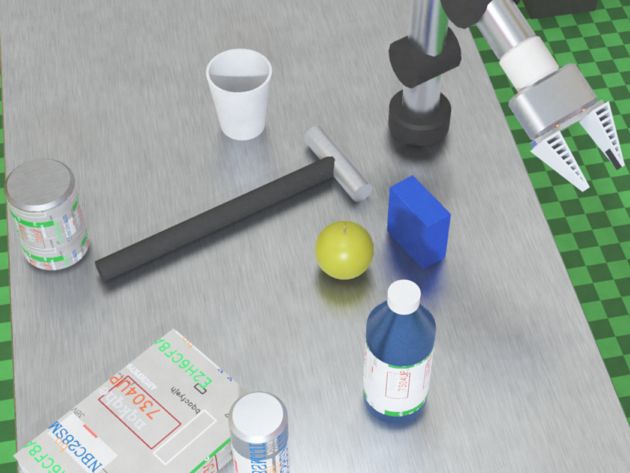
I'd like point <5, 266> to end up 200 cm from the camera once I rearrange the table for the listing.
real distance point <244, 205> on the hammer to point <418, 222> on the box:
20.7 cm
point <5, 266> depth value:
228 cm
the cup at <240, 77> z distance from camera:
145.3 cm
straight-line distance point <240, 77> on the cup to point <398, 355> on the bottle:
48.8 cm
